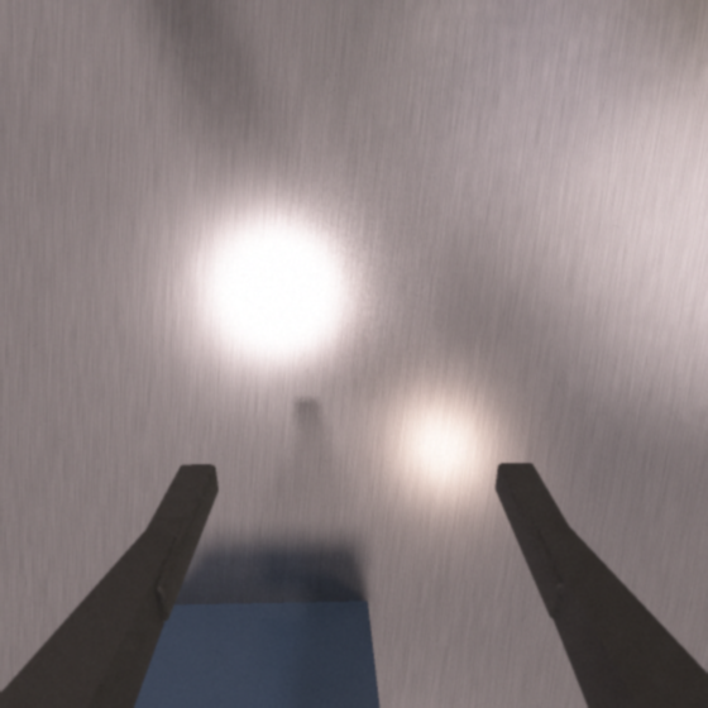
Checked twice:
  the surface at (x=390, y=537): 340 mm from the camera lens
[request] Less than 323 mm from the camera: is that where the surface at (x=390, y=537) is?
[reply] No.
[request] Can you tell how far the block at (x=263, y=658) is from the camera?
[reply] The camera is separated from the block at (x=263, y=658) by 291 mm.
